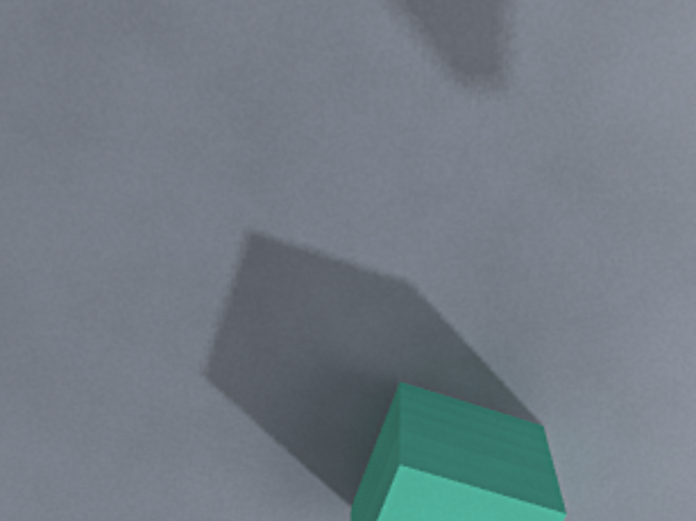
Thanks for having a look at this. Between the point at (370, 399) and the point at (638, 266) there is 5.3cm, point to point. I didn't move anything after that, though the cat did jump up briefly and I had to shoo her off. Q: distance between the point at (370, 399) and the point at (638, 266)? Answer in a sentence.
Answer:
It comes to 5.3cm.
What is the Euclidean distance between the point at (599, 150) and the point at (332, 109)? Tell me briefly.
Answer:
4.5cm
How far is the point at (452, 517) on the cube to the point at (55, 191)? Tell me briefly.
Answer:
8.4cm
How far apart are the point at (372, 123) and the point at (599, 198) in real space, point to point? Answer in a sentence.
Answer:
I get 4cm.
